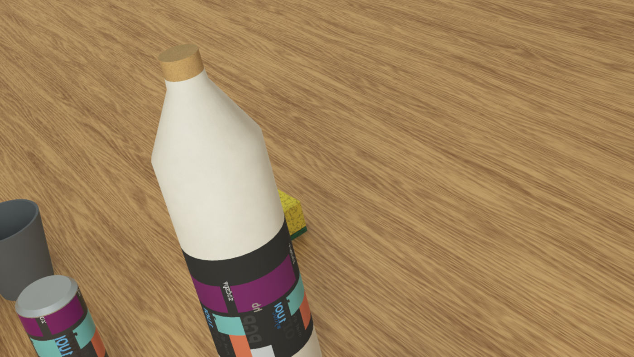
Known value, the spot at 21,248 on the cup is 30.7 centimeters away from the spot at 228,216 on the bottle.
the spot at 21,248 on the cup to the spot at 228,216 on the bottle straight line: 30.7 centimeters
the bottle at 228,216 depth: 56.5 centimeters
